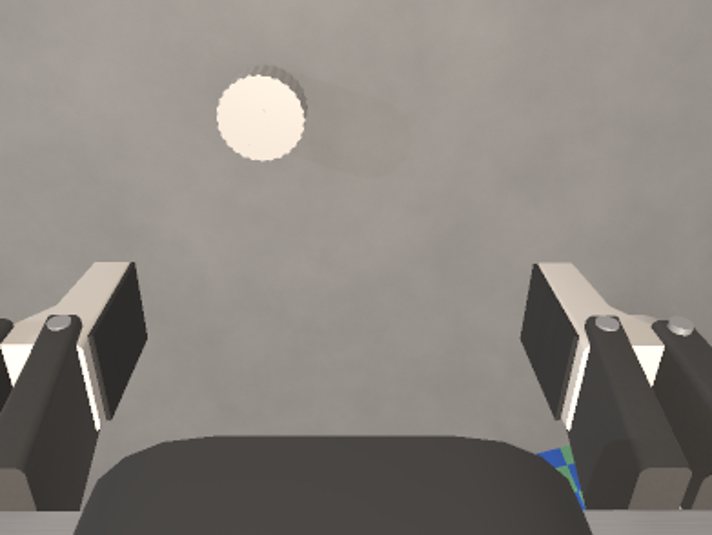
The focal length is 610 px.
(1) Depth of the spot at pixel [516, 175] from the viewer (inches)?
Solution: 15.6 inches
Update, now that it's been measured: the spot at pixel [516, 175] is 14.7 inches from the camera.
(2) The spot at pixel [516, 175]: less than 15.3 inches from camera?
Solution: yes
